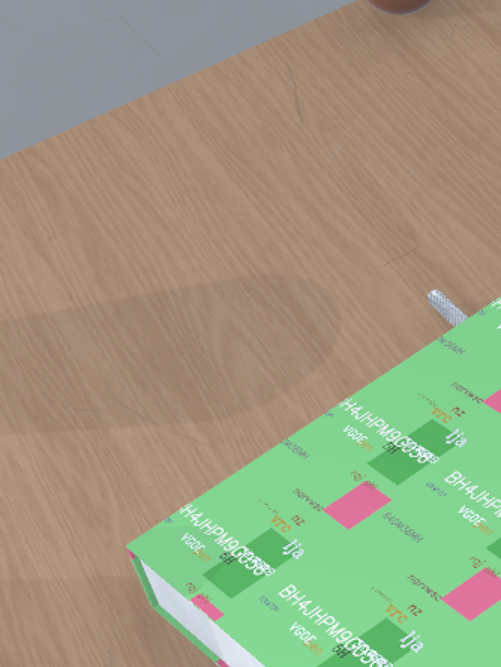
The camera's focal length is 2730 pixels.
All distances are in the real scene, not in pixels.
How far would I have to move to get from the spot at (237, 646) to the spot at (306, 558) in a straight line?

35 mm.

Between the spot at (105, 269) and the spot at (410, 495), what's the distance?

253 mm.

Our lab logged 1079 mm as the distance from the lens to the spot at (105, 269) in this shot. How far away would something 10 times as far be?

10790 mm.

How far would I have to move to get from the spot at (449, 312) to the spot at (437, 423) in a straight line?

91 mm.

